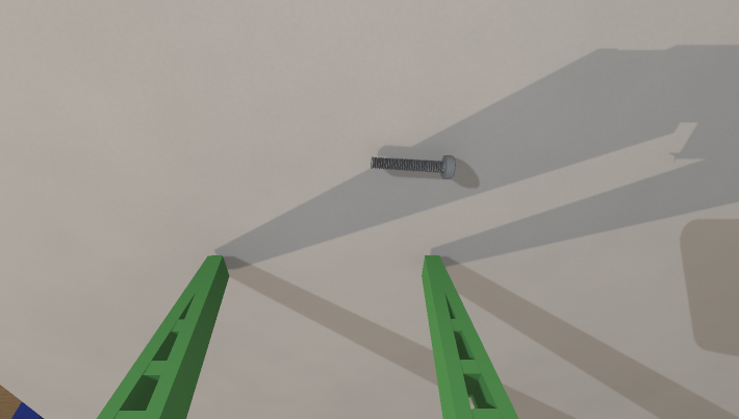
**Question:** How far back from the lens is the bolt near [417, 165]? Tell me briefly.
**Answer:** The distance from the camera to the bolt near [417, 165] is 9.3 cm.

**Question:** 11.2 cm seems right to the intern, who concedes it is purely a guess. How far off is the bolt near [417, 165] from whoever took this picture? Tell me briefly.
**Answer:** The bolt near [417, 165] has a depth from the camera of 9.3 cm.

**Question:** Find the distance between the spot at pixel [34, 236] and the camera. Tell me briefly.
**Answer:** Along the camera's viewing axis, the spot at pixel [34, 236] is 11 cm out.

